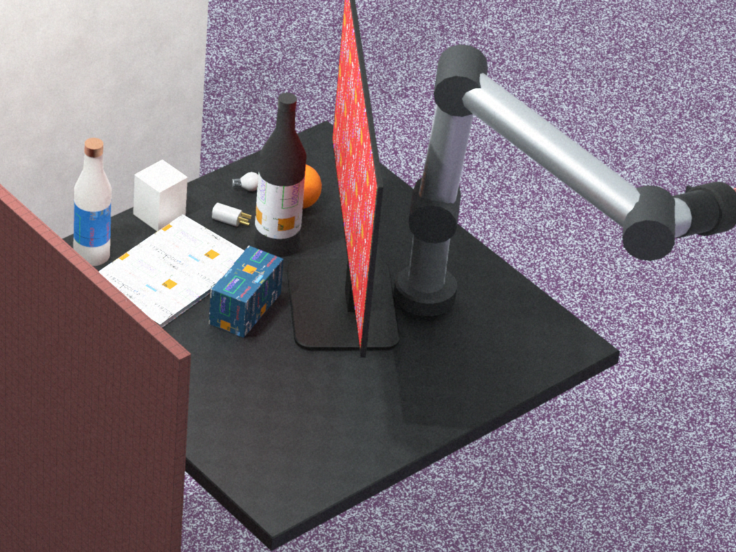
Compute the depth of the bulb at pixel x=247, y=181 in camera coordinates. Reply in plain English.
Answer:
In camera coordinates, the bulb at pixel x=247, y=181 has a depth of 4.96 meters.
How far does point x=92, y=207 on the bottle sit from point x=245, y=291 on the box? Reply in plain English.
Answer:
As the crow flies, point x=245, y=291 on the box to point x=92, y=207 on the bottle is 0.29 meters.
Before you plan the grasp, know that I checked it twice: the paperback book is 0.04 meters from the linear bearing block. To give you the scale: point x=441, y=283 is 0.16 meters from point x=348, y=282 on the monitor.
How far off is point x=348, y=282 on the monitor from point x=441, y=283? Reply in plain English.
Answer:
As the crow flies, point x=348, y=282 on the monitor to point x=441, y=283 is 0.16 meters.
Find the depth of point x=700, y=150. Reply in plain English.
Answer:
The z-distance from the camera to point x=700, y=150 is 6.85 meters.
